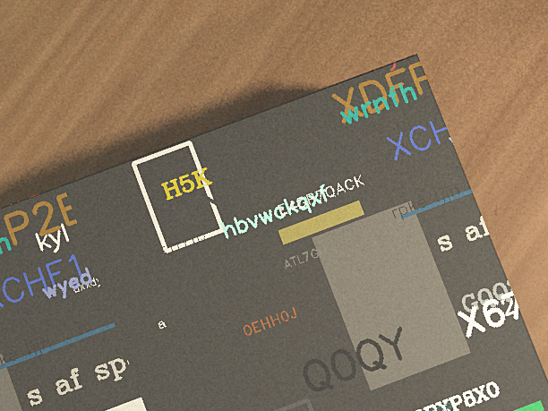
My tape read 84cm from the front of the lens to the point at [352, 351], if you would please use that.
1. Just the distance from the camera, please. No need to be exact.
84cm
